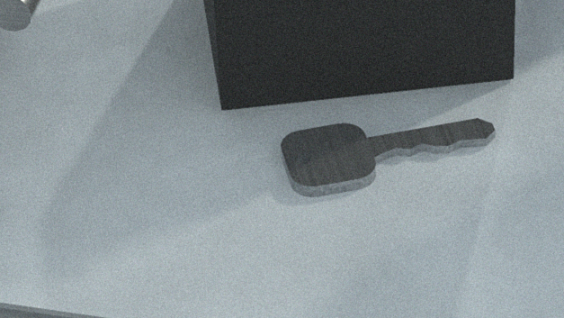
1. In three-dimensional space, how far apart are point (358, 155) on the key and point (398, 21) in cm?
3.6
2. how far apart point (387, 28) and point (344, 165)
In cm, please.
3.7
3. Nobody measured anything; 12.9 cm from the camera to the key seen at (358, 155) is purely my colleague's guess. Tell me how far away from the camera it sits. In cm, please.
69.5
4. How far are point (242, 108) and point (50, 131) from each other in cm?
4.9
